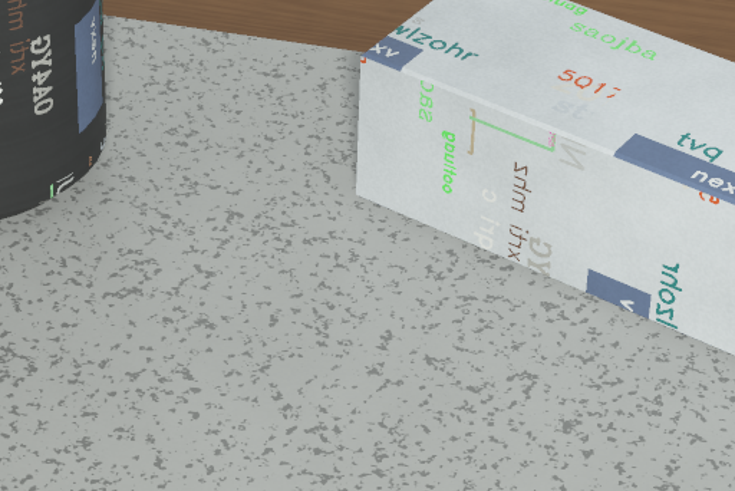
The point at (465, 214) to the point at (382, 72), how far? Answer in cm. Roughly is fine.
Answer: Around 4 cm, point to point.
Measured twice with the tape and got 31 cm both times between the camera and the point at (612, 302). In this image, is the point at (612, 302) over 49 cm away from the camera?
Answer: No
